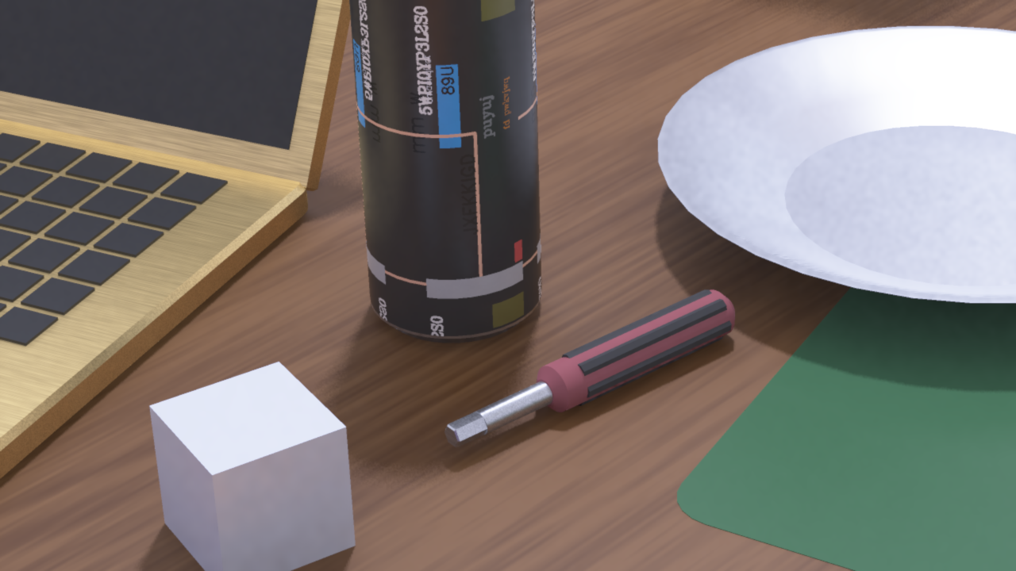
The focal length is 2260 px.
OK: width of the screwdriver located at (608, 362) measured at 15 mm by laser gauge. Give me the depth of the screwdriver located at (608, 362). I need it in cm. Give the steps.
Physical size ≈ 1.5 cm (your figure)
Endpoints: (578, 347), (601, 396)
Apparent size = √((601 − 578)² + (396 − 347)²) = 54 px
Depth = focal length × physical size / apparent size = 2260 × 1.5 / 54 = 62.8 cm
